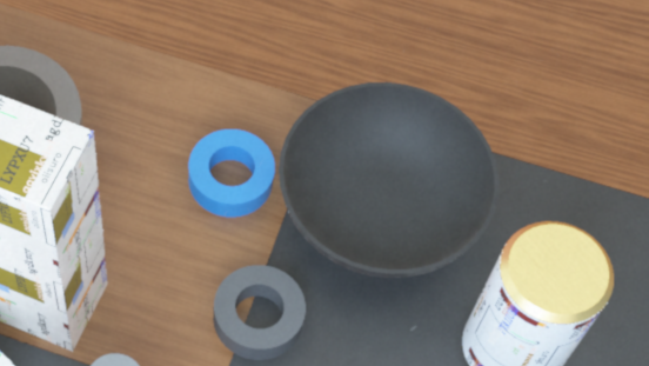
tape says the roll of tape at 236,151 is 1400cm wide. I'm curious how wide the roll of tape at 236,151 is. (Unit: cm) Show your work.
1400cm can't be right, so I'll go by the picture.
Depth: about 93.3 cm
Opposite edges: (188, 173), (273, 173)
Apparent size = 273 - 188 = 85 px
Focal length: about 1360 px
Actual size = depth * apparent size / focal length = 93.3 * 85 / 1360 = 5.8 cm
